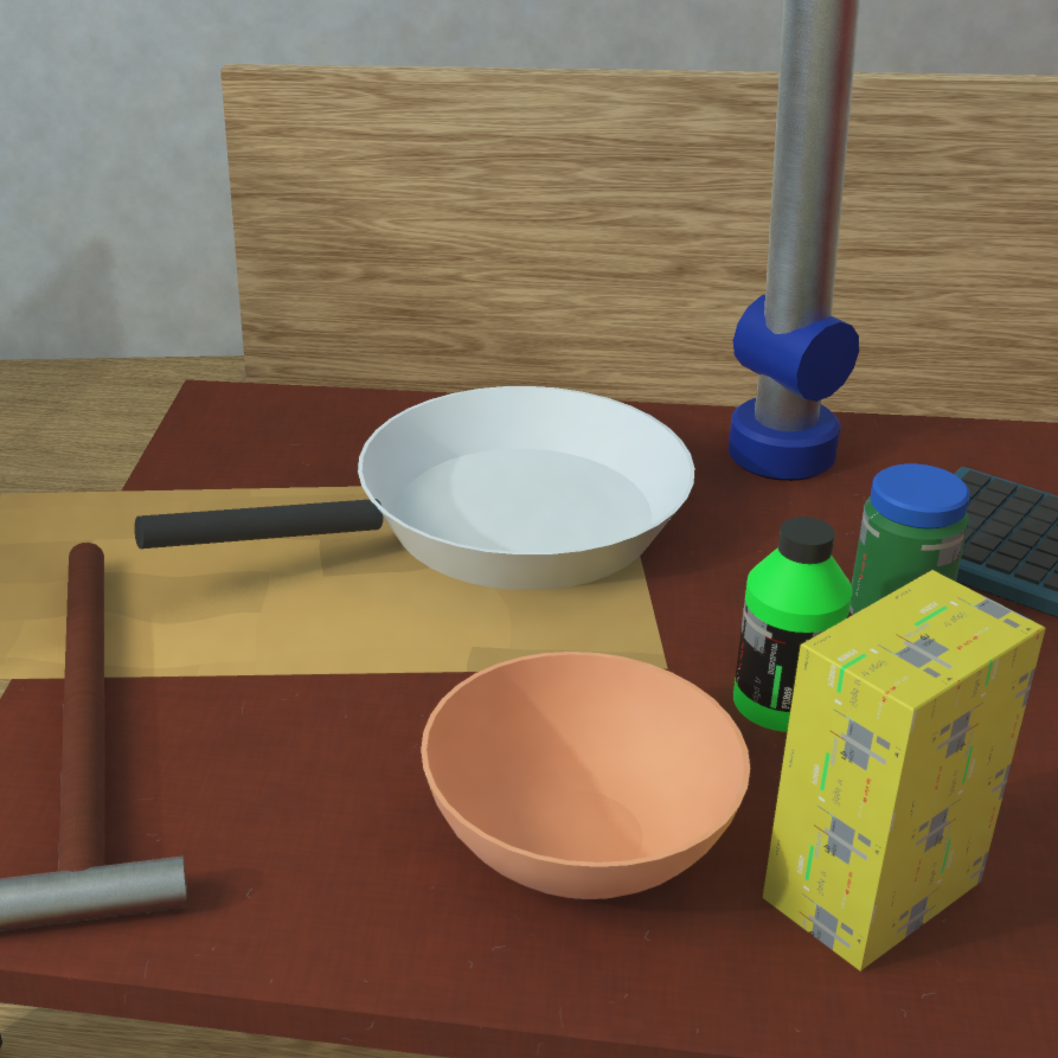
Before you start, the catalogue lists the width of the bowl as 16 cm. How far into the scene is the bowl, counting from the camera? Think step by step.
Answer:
Physical span ~ 16.0 cm (given)
Edge pixels: (425, 775), (748, 775)
Apparent span = 748 - 425 = 323 px
Focal length ~ 1540 px
Distance from the camera = focal length * physical span / apparent span = 1540 * 16.0 / 323 = 76.3 cm
